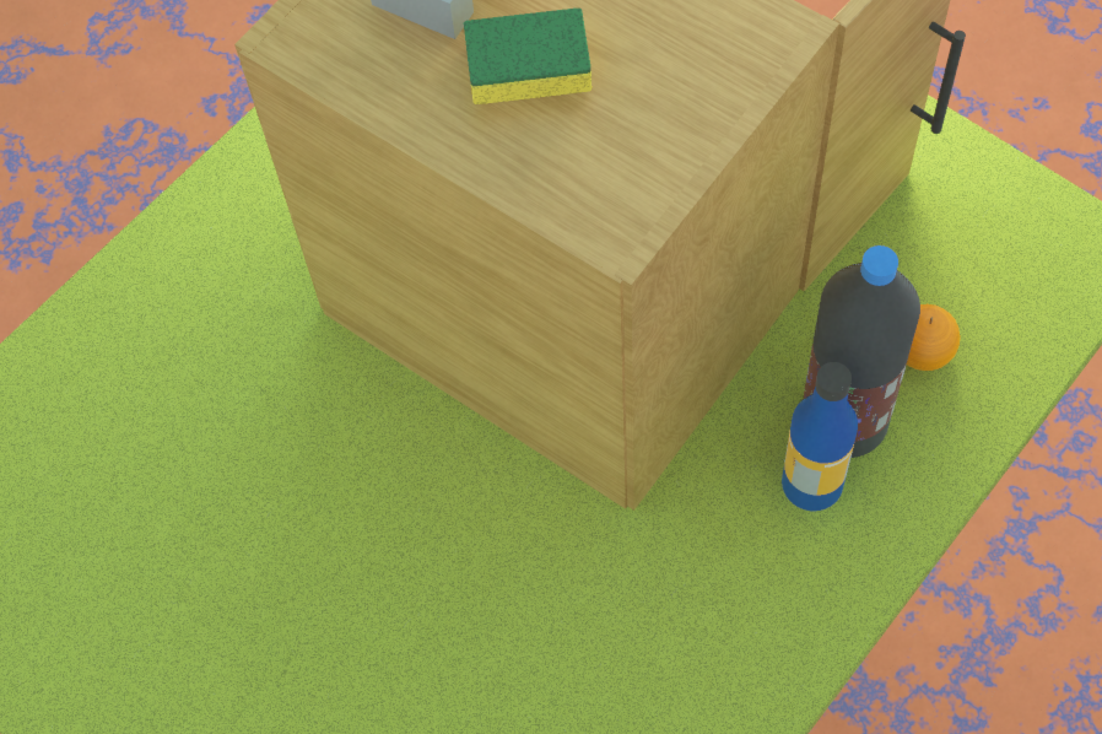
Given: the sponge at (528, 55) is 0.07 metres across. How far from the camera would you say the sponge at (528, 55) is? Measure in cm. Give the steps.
True span = 7.0 cm (from the question)
Endpoints: (468, 63), (587, 48)
Apparent span = √((587 − 468)² + (63 − 48)²) = 120 px
Focal length ≈ 1820 px
Depth = focal length × true span ÷ apparent span = 1820 × 7.0 ÷ 120 = 106.2 cm
